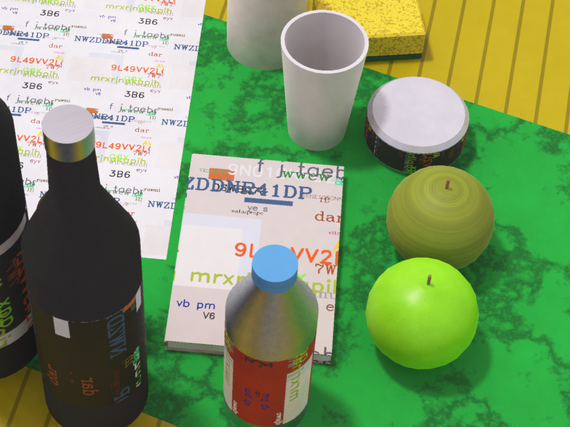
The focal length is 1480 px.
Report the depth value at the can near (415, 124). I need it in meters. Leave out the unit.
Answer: 1.22
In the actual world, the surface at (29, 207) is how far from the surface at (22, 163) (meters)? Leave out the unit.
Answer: 0.047
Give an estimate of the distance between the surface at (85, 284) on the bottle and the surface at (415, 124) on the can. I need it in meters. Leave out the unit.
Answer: 0.396
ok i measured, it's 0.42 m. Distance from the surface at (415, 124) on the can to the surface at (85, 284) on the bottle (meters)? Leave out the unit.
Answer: 0.42
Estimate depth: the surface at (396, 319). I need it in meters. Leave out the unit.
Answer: 1.132
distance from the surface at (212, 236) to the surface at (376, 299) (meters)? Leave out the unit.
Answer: 0.166
